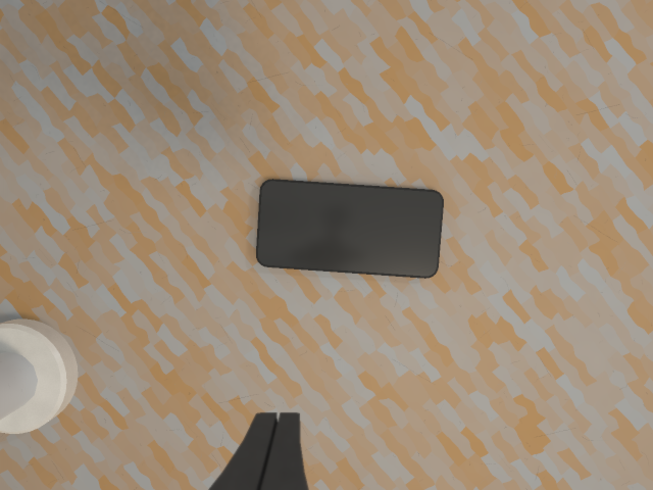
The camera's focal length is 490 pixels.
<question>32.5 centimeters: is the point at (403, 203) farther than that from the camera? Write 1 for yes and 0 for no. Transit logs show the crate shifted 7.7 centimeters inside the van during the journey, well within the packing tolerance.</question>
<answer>1</answer>
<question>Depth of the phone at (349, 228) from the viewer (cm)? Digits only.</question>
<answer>38.8</answer>
